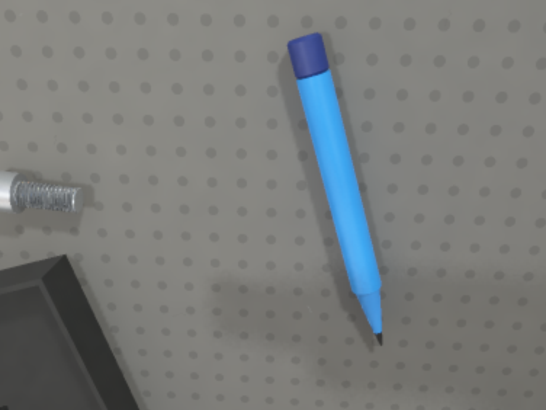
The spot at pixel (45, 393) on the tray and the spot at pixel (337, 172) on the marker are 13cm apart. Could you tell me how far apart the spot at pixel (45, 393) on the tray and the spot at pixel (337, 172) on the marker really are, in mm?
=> 130 mm
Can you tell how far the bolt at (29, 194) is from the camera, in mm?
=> 161 mm
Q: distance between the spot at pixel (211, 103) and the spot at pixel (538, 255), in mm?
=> 105 mm
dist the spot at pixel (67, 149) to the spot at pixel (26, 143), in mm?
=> 12 mm
